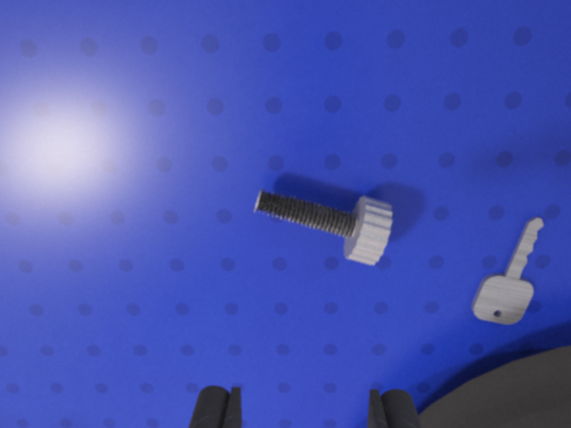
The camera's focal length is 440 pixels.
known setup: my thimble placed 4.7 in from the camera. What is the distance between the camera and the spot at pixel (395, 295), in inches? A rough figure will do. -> About 9 in from the camera.
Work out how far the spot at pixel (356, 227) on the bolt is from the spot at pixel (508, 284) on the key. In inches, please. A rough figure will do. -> I'd say 3 in.
